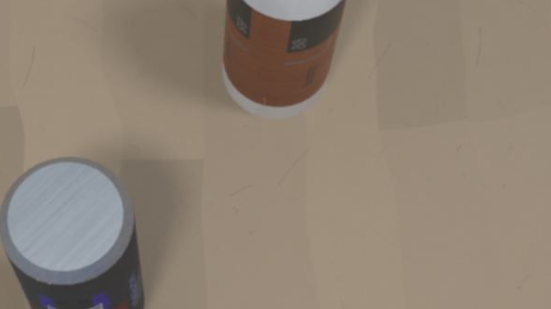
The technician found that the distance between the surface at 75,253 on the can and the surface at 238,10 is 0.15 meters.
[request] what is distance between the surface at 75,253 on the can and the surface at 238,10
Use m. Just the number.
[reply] 0.15
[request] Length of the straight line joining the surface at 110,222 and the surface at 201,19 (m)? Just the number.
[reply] 0.214
